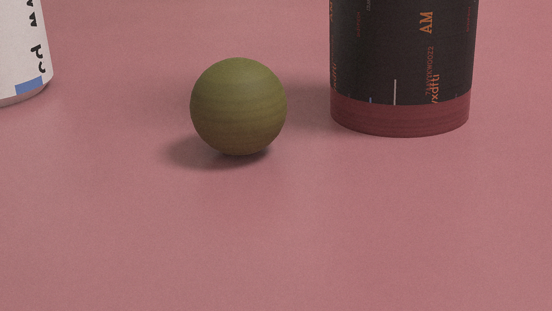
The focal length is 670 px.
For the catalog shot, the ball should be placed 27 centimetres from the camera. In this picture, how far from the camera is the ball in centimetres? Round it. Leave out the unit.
25

